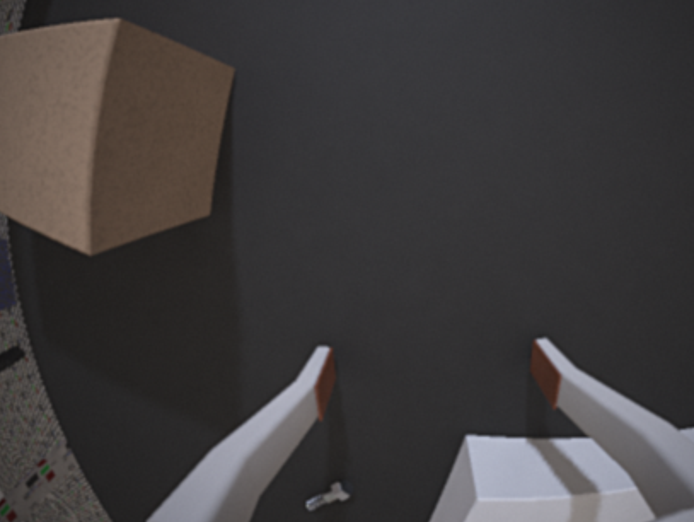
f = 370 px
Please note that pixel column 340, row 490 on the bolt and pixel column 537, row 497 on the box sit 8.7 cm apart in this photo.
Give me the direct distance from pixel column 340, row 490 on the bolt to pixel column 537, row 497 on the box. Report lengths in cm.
8.7 cm
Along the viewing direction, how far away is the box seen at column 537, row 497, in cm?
10.3 cm
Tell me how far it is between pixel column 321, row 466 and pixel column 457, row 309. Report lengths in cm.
10.1 cm
